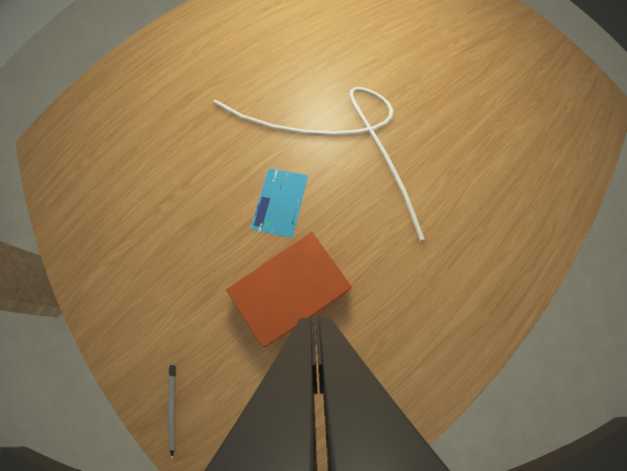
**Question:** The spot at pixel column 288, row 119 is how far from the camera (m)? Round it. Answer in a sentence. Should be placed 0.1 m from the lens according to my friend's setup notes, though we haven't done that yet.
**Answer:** The camera sees the spot at pixel column 288, row 119 at a depth of 0.42 m.

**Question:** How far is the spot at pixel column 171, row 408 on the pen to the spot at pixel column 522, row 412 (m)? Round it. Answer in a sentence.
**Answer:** As the crow flies, the spot at pixel column 171, row 408 on the pen to the spot at pixel column 522, row 412 is 1.54 m.

